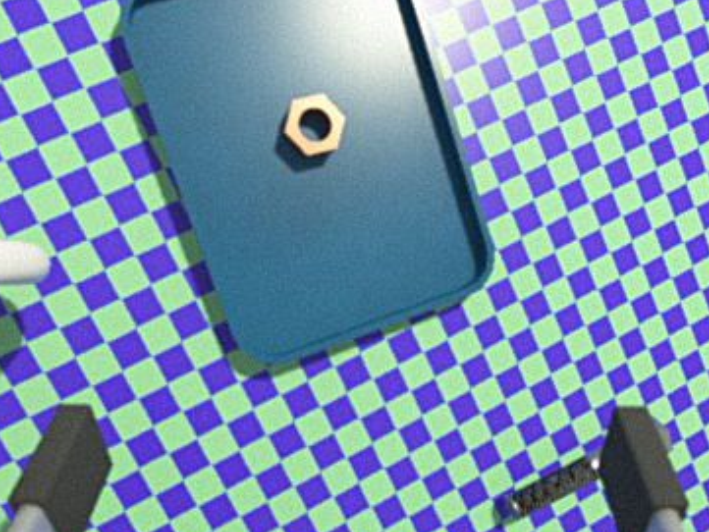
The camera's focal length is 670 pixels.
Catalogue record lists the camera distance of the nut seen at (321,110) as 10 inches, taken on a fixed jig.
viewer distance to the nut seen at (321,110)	10 inches
